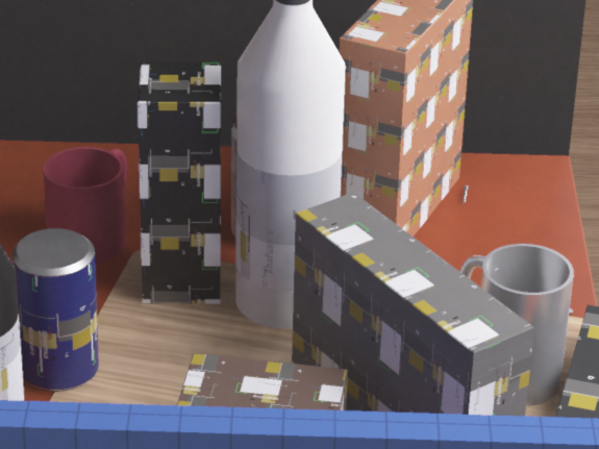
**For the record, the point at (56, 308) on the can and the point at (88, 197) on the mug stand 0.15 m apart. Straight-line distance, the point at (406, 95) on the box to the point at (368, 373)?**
Straight line: 0.21 m.

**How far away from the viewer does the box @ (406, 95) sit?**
1.36 m.

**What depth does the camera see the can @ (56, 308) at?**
1.25 m from the camera.

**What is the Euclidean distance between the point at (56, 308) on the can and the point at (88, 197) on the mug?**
The stated value is 0.15 m.

